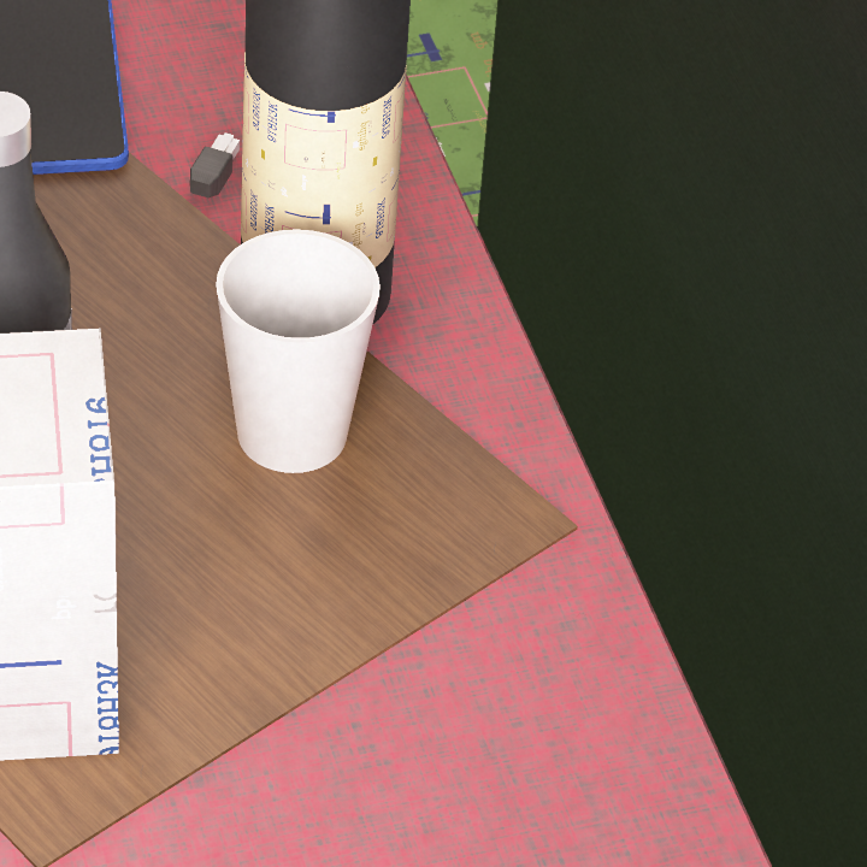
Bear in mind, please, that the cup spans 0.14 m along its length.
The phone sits 2.18 m from the camera.
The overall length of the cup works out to 0.14 m.
